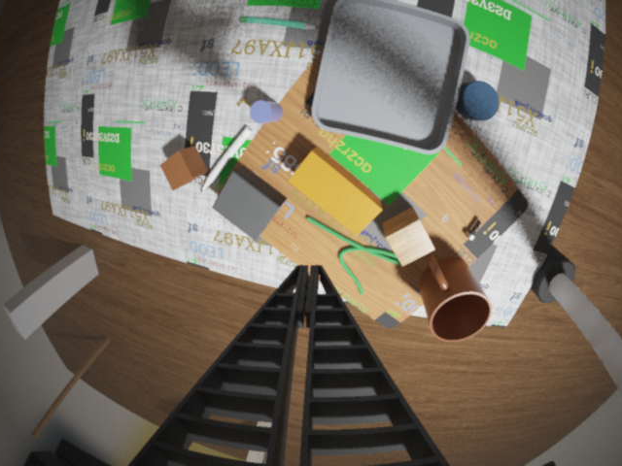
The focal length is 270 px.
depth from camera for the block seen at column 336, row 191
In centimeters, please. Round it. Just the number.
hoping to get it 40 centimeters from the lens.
31

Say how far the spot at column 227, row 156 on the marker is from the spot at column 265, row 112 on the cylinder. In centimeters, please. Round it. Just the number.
10

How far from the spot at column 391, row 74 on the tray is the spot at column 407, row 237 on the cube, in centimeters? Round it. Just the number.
20

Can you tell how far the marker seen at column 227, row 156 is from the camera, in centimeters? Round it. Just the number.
35

